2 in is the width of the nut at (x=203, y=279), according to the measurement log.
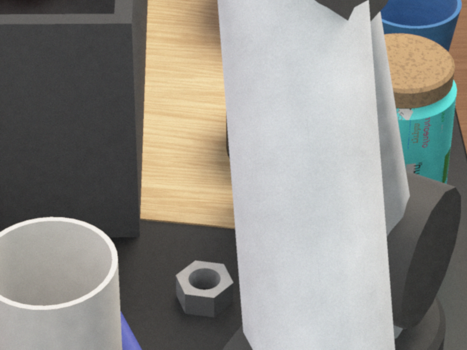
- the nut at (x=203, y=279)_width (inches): 2
